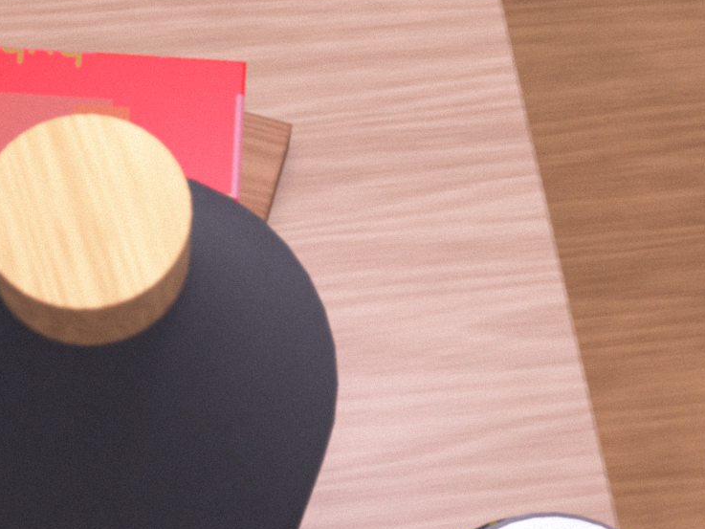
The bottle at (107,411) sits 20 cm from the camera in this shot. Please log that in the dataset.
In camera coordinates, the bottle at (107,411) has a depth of 20 cm.
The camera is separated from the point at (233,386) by 21 cm.
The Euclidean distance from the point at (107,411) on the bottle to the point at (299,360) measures 4 cm.
